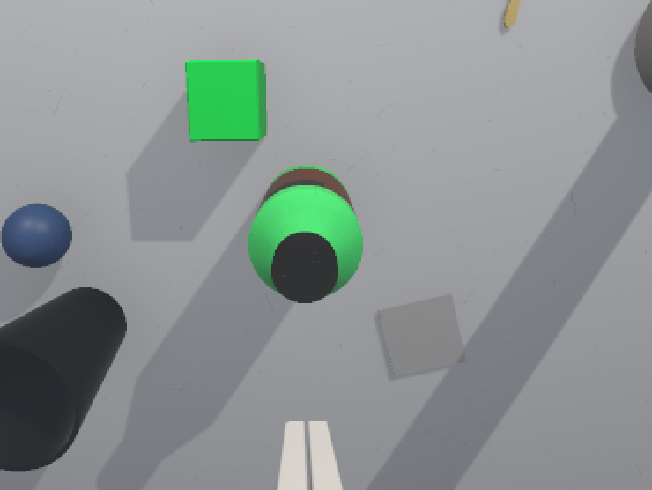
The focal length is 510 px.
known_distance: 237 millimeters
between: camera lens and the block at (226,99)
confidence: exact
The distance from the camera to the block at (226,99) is 237 millimeters.
